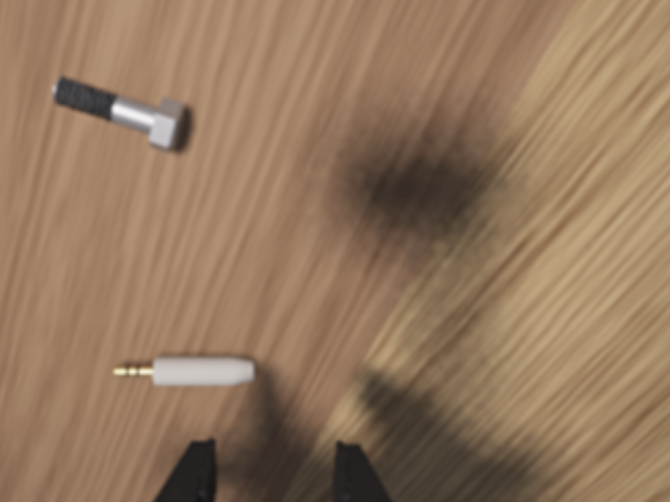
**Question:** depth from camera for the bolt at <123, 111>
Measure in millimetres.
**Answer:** That's 117 mm.

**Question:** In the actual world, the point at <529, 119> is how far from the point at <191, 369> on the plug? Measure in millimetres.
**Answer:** About 129 mm.

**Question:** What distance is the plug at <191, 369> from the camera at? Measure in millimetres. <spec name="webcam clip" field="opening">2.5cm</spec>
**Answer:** 156 mm, roughly.

